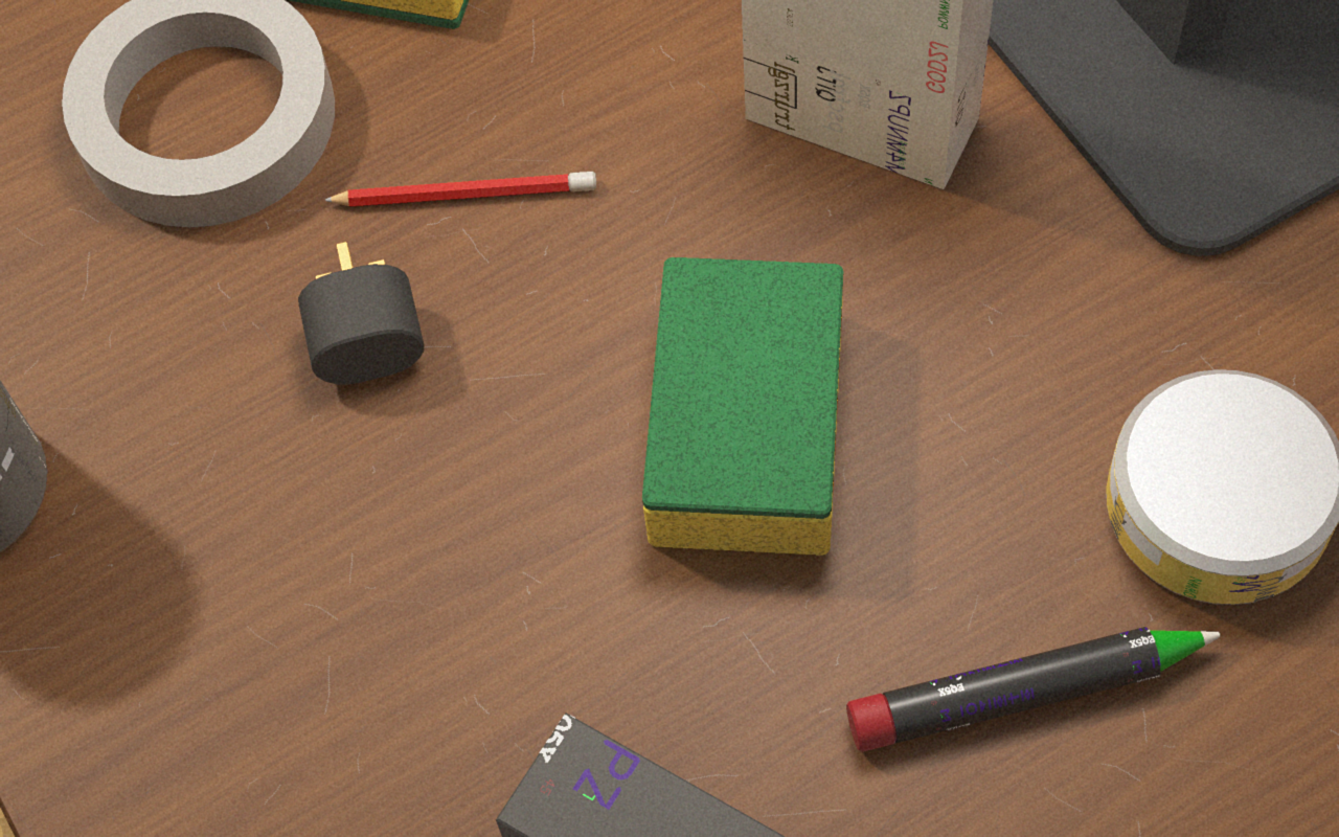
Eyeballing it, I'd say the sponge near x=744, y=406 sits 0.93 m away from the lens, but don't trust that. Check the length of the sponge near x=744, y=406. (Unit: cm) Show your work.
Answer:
Distance ≈ 87.4 cm
Opposite edges: (734, 549), (749, 261)
Size in pixels = √((749 − 734)² + (549 − 261)²) = 288 px
Focal length ≈ 2280 px
Physical size = distance × size in pixels / focal length = 87.4 × 288 / 2280 = 11.0 cm
